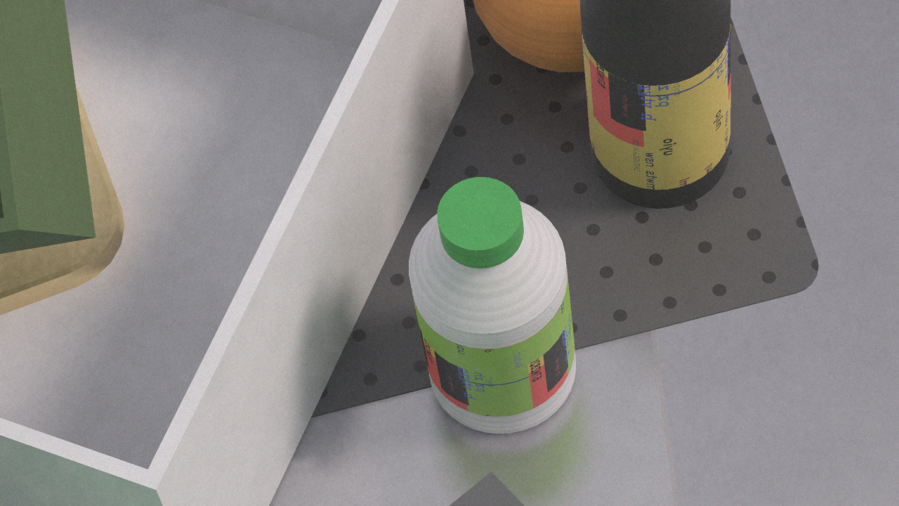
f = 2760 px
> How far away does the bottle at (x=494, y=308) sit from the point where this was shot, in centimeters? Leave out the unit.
98.5
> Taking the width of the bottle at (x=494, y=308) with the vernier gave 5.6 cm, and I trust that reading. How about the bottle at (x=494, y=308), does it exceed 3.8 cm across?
yes
